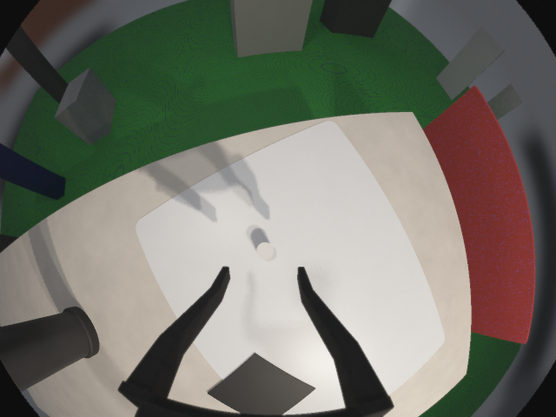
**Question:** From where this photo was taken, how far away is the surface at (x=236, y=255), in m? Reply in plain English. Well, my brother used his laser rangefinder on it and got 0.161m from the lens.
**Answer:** I'll go with the given 0.161 metres.

